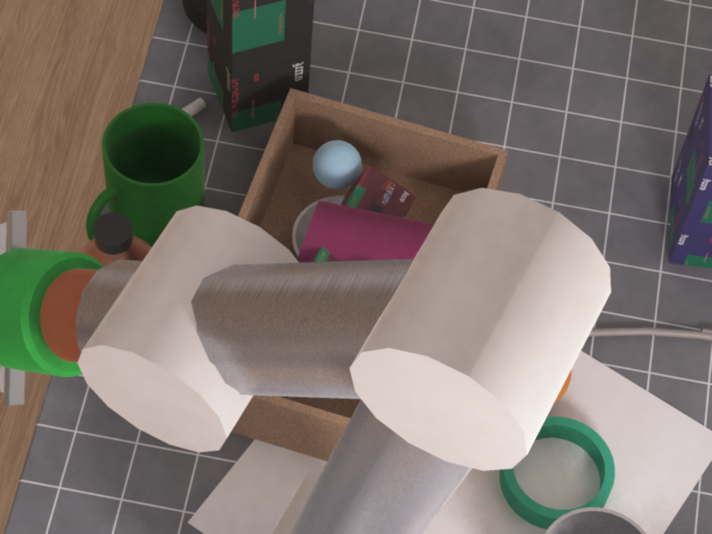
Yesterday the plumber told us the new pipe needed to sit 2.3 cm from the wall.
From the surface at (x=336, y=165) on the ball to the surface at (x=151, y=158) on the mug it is 17.2 cm.
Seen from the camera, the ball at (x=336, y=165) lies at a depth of 161.9 cm.
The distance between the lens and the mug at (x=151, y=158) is 166.6 cm.
